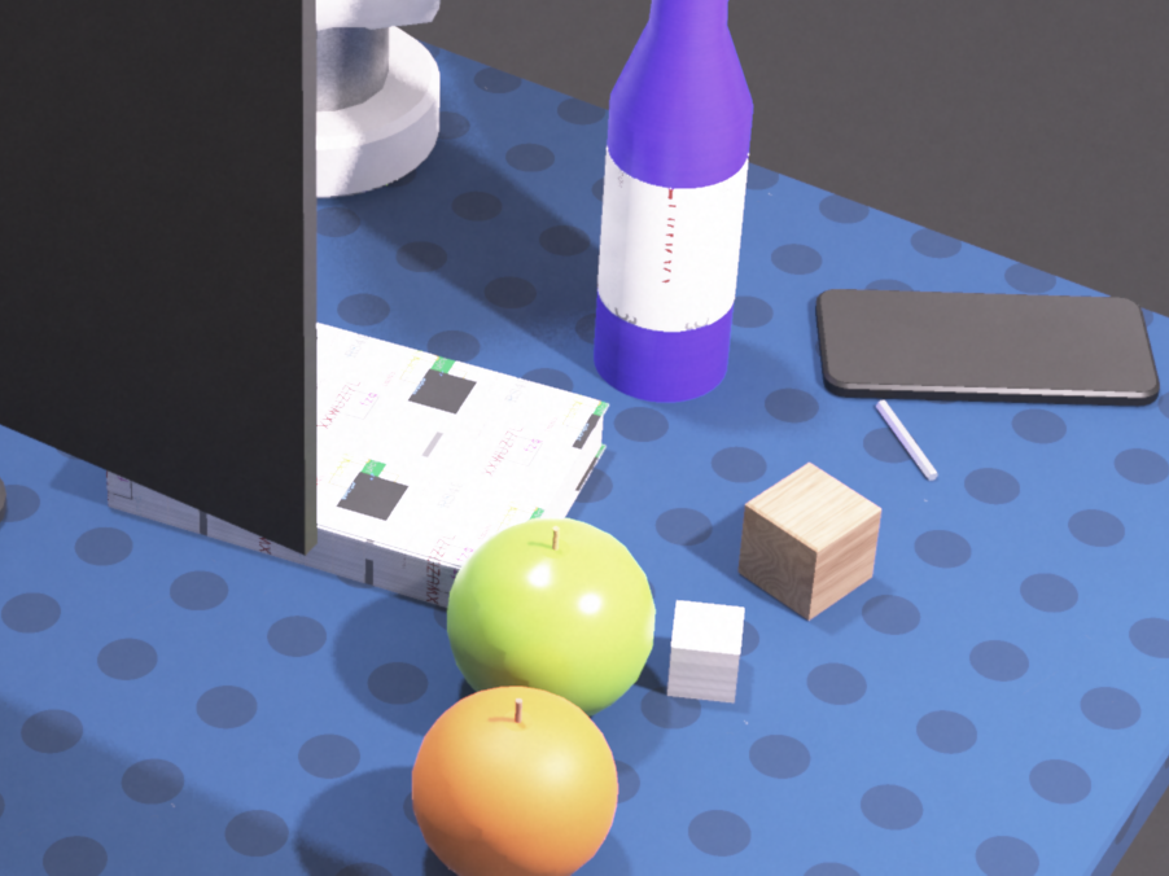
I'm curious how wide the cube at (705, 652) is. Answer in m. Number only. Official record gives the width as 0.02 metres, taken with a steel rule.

0.02

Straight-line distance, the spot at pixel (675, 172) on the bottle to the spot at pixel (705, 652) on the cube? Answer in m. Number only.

0.16

